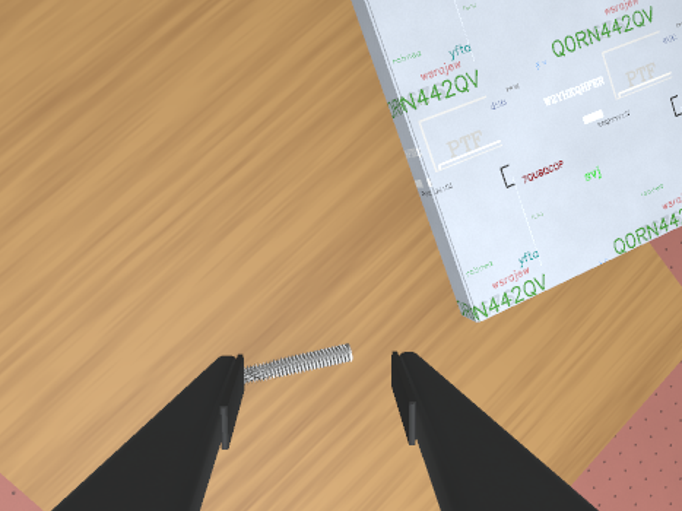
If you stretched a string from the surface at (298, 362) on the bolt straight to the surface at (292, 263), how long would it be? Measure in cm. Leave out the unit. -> 4.1
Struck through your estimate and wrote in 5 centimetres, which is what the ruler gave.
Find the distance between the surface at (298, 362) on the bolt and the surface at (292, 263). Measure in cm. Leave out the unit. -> 5
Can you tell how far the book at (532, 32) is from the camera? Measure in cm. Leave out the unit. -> 27
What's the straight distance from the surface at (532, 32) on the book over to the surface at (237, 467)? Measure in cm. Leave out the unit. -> 27.7
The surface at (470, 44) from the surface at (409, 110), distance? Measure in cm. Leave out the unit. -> 4.9
